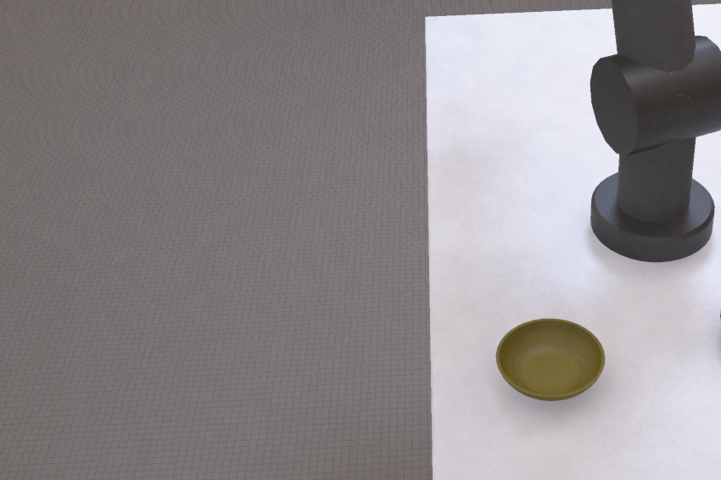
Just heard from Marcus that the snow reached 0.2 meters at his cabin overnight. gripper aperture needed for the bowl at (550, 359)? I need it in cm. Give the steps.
Depth ≈ 108.6 cm
Edge pixels: (496, 359), (604, 359)
Size in pixels = 604 - 496 = 108 px
Focal length ≈ 1130 px
Physical size = depth · size in pixels / focal length = 108.6 · 108 / 1130 = 10.4 cm
